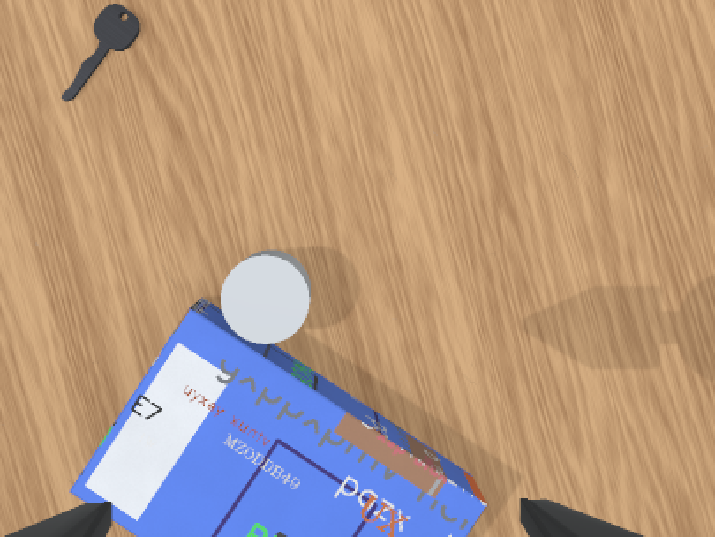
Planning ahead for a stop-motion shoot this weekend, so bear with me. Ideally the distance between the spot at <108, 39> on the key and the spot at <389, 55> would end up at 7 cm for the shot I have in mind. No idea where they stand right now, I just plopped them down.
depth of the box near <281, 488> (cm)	31
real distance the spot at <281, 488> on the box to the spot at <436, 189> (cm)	15
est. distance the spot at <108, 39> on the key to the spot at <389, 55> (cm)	13
